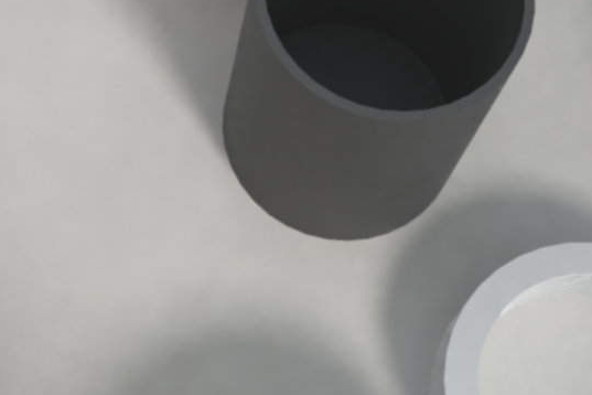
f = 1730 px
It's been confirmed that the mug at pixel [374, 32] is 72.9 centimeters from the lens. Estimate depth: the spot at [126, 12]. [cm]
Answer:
72.4 centimeters
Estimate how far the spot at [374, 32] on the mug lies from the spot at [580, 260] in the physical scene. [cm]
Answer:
13 centimeters
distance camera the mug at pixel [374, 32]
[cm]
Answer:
72.9 centimeters
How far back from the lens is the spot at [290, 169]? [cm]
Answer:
64.8 centimeters
